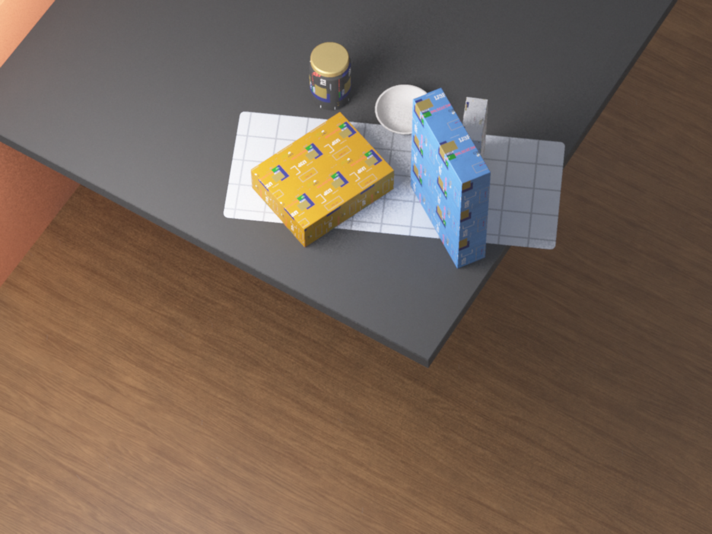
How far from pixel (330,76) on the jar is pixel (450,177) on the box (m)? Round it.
0.4
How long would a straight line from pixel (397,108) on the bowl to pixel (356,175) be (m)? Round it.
0.2
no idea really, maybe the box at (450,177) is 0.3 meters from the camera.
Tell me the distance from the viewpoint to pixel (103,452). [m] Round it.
5.7
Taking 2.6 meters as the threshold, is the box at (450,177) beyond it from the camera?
yes
